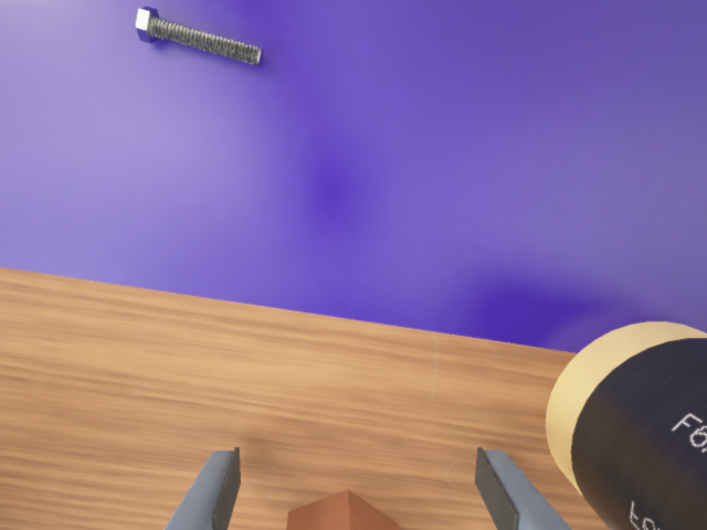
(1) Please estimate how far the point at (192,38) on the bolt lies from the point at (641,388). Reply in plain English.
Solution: The point at (192,38) on the bolt and the point at (641,388) are 15.1 cm apart.
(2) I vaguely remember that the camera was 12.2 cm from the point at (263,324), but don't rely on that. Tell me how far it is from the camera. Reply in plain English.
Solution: The distance between the lens and the point at (263,324) is 13.1 cm.
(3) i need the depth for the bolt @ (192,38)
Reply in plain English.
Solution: The distance between the lens and the bolt @ (192,38) is 11 cm.
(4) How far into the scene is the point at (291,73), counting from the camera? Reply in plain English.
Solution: The depth of the point at (291,73) is 11.9 cm.
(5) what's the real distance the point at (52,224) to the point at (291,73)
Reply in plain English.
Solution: A straight line from the point at (52,224) to the point at (291,73) would be 8.5 cm long.
